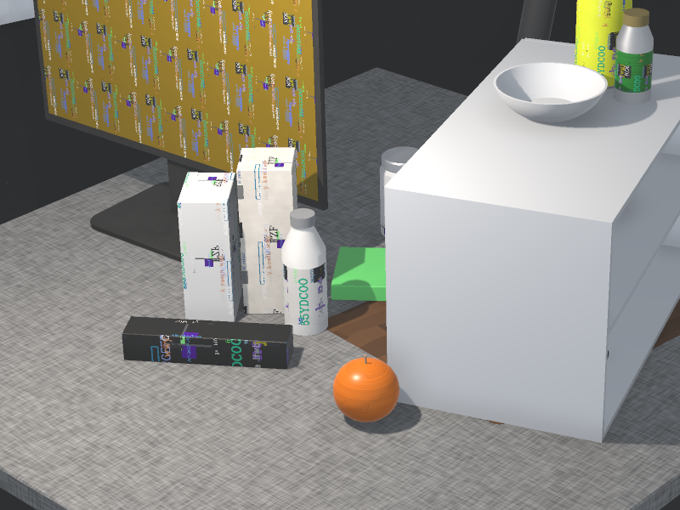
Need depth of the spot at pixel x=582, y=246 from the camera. around 1.96 meters
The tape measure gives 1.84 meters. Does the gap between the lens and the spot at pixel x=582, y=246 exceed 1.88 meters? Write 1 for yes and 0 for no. 0
